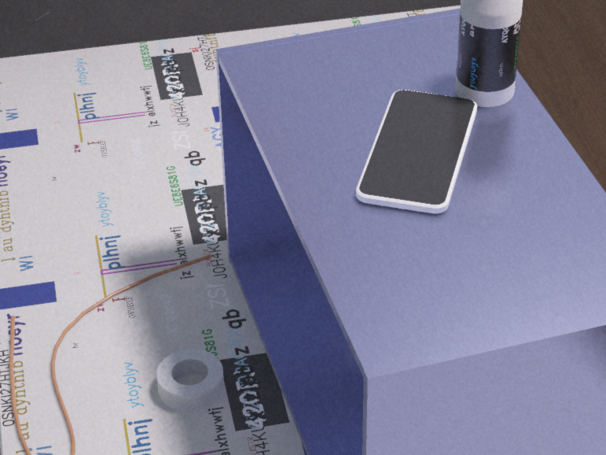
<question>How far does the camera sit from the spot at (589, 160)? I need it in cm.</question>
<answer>About 279 centimeters</answer>
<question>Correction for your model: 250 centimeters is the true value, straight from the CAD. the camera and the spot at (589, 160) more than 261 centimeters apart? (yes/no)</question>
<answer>No</answer>
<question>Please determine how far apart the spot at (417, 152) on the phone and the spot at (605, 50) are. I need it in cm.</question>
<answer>About 176.8 centimeters</answer>
